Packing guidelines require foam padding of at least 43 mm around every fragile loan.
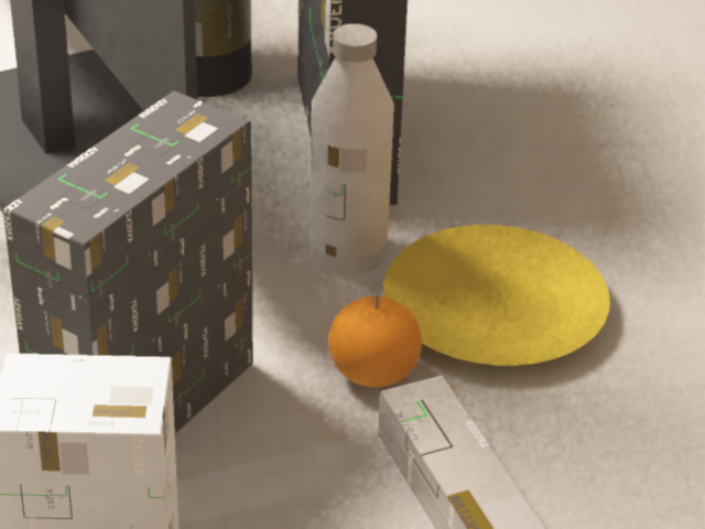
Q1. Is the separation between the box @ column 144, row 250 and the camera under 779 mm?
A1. no

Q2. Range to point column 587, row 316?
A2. Close to 1260 mm.

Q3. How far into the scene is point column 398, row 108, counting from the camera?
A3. I'd say 1330 mm.

